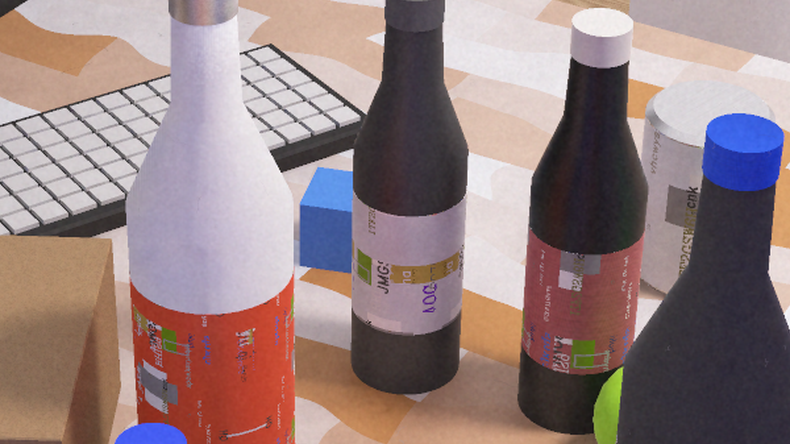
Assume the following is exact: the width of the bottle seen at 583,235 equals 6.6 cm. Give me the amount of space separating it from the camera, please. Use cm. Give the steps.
Physical size = 6.6 cm (your figure)
Edge pixels: (530, 217), (644, 225)
Size in pixels = sqrt((644 - 530)^2 + (225 - 217)^2) = 114 px
Focal length ≈ 2190 px
Depth = focal length * physical size / size in pixels = 2190 * 6.6 / 114 = 126.8 cm
